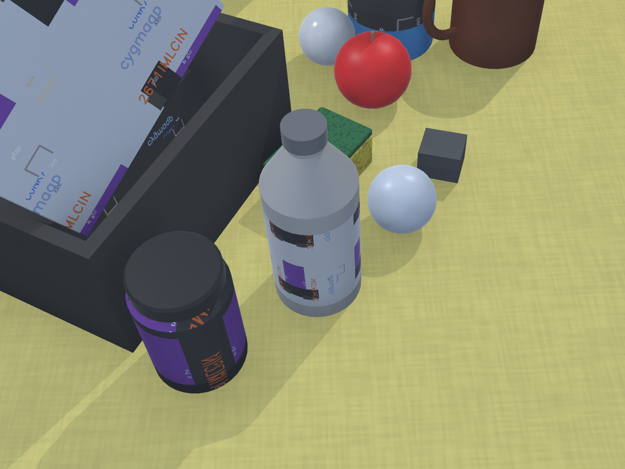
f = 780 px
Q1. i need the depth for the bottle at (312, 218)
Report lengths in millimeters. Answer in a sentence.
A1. I'd say 515 mm.

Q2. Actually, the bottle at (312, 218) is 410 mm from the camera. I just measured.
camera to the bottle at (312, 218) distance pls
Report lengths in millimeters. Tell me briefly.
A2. From what you told me, 410 mm.

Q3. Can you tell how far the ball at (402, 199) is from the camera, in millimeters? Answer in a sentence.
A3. The camera is 488 mm from the ball at (402, 199).

